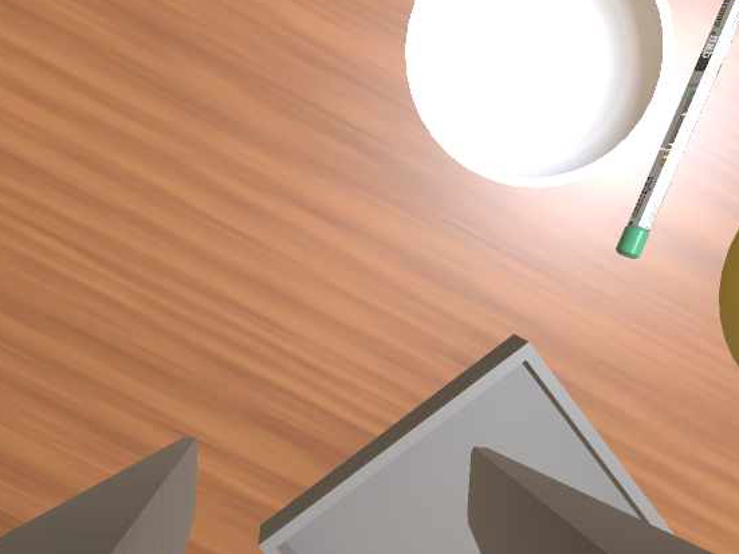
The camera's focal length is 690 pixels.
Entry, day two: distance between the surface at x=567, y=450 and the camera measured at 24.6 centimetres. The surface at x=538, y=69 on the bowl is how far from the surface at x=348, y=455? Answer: 14.5 centimetres
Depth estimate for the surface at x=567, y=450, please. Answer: 24.6 centimetres
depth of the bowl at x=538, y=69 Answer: 23.3 centimetres
